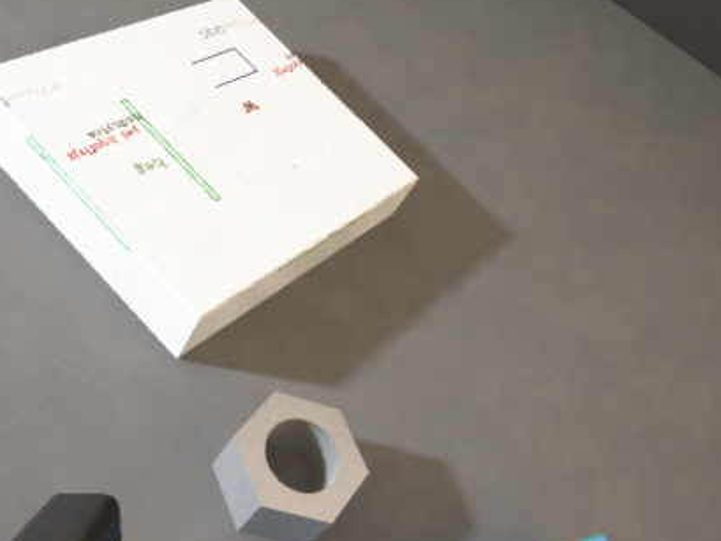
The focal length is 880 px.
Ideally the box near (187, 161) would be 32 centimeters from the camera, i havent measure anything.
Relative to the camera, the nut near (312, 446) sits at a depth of 28.1 centimeters.
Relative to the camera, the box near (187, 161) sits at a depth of 30.9 centimeters.
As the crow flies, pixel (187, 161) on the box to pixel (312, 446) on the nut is 10.9 centimeters.
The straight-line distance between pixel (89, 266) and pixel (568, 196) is 24.9 centimeters.
